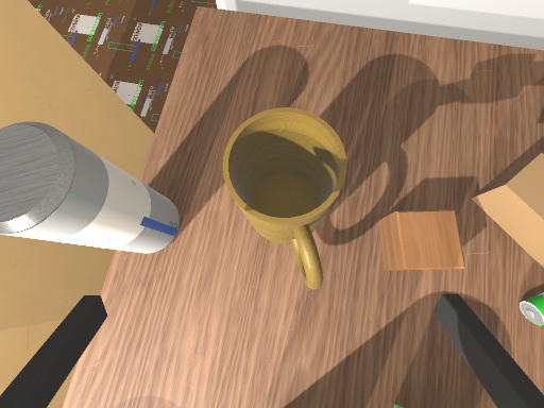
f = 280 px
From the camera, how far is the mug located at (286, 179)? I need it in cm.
About 25 centimeters.
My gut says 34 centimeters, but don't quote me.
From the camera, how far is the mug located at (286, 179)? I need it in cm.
About 25 centimeters.
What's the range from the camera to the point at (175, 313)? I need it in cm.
About 23.1 centimeters.
